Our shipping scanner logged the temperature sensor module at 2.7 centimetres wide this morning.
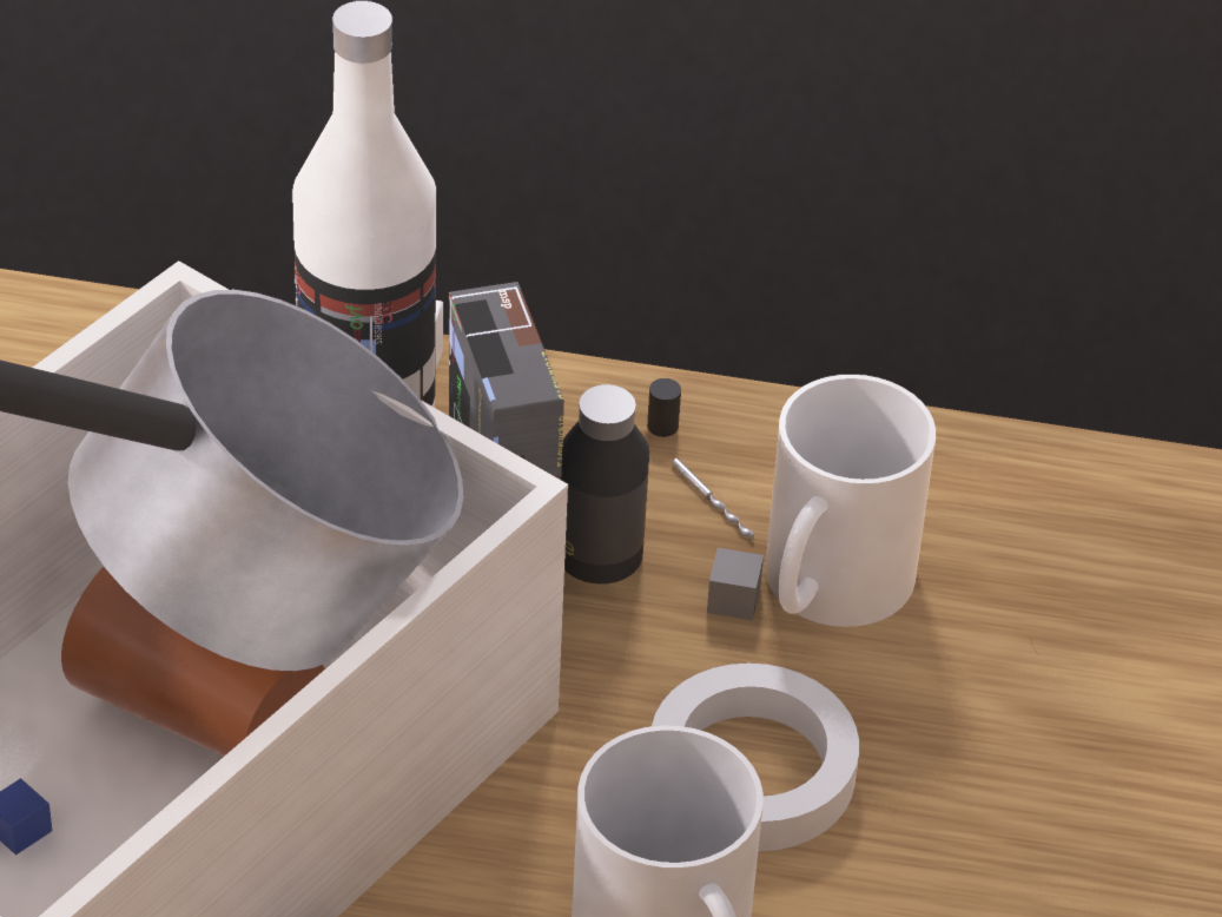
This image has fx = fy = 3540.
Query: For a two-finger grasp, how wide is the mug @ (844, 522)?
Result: 8 centimetres.
